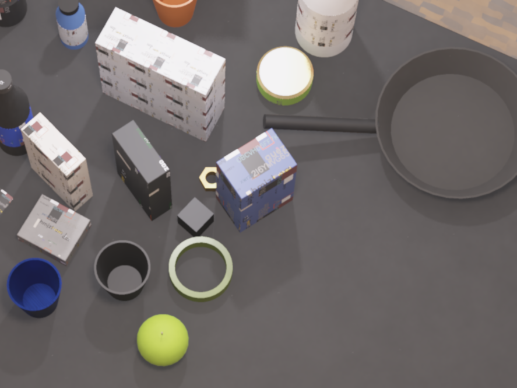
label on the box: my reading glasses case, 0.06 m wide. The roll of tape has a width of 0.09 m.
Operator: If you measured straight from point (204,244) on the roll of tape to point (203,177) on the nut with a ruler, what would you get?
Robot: 0.1 m
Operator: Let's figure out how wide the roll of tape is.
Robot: 0.09 m
